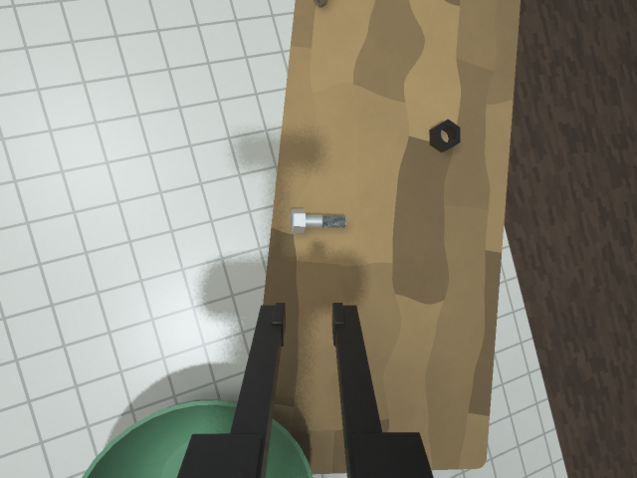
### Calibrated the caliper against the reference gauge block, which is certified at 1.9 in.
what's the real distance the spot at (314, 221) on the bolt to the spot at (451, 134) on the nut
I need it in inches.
About 6.6 in apart.

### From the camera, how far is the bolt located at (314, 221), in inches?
The bolt located at (314, 221) sits about 12.6 in away.

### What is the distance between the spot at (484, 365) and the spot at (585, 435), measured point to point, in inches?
~51.7 in

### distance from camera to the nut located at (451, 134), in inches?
Roughly 14.3 in from the viewpoint.

